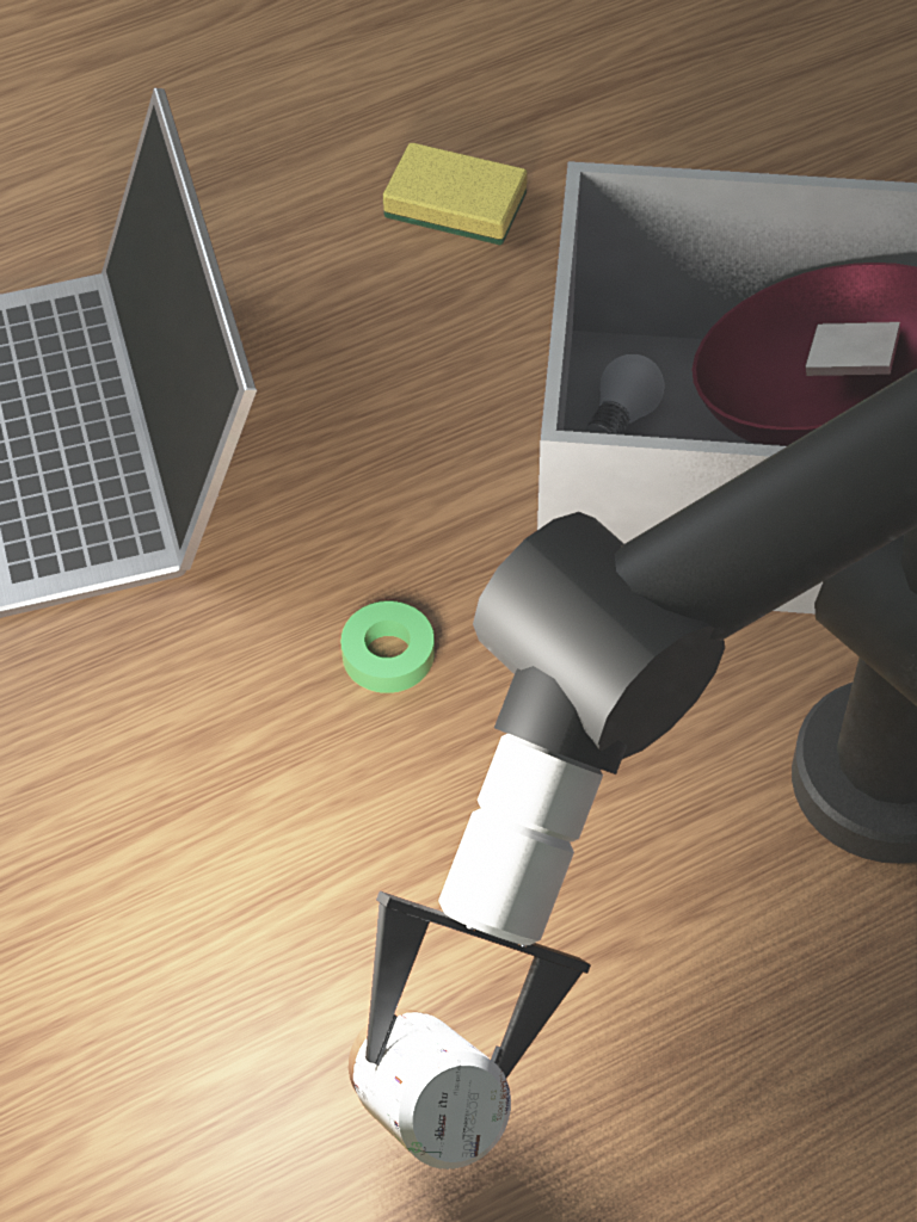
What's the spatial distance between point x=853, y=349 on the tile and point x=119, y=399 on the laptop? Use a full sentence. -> The straight-line distance between point x=853, y=349 on the tile and point x=119, y=399 on the laptop is 0.54 m.
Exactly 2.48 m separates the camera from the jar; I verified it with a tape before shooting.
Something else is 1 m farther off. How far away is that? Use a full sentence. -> Going by the figure you gave, it's 3.48 m.
